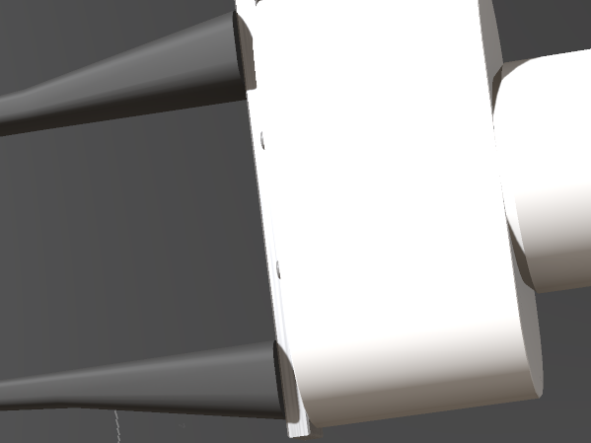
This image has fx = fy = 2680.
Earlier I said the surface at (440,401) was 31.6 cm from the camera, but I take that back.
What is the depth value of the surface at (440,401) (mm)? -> 687 millimetres
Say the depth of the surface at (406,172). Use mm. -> 680 millimetres
